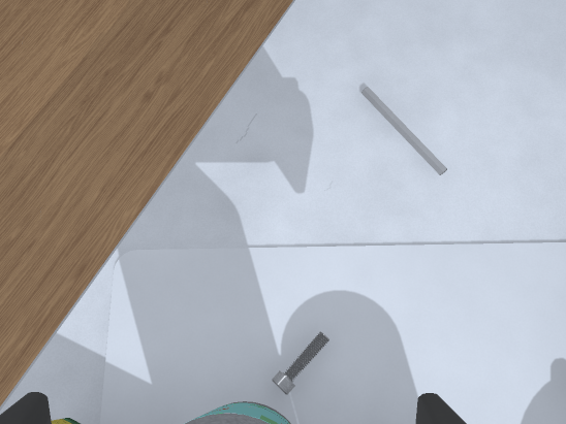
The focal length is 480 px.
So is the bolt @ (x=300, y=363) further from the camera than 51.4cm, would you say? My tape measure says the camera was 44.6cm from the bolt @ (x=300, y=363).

No.

